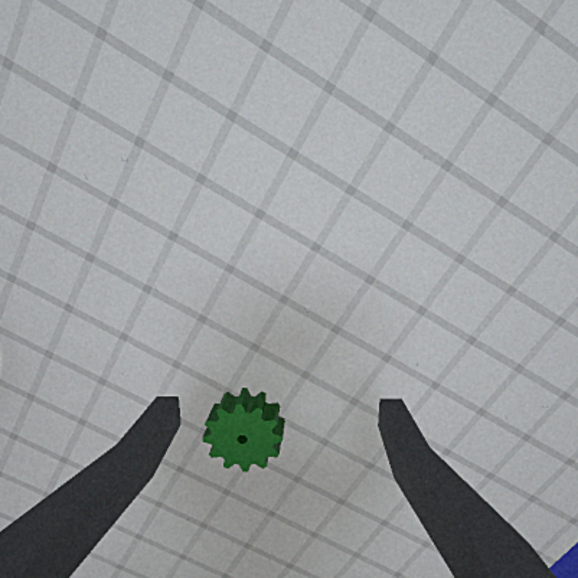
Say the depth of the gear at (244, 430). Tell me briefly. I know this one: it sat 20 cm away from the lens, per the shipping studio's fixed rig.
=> It's 20 cm.
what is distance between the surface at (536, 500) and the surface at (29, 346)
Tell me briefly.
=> Straight line: 31.4 cm.
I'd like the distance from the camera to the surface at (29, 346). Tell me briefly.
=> Depth: 21.3 cm.
